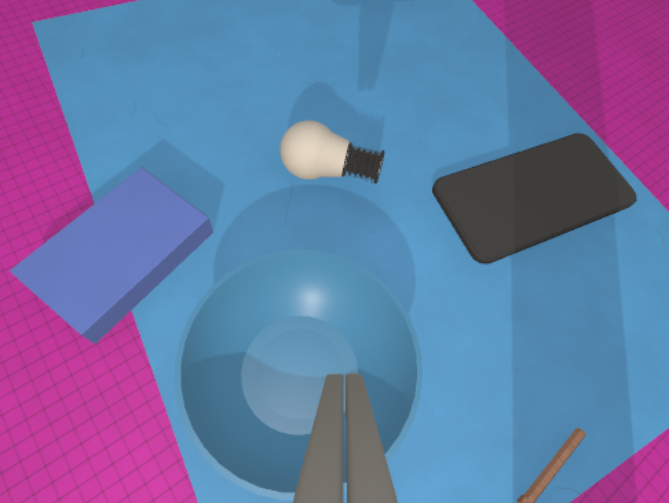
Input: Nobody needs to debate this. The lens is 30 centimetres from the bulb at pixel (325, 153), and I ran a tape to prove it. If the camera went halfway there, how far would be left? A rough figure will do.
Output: It works out to 15 centimetres.
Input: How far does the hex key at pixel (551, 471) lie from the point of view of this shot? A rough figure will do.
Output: It's 25 centimetres away.
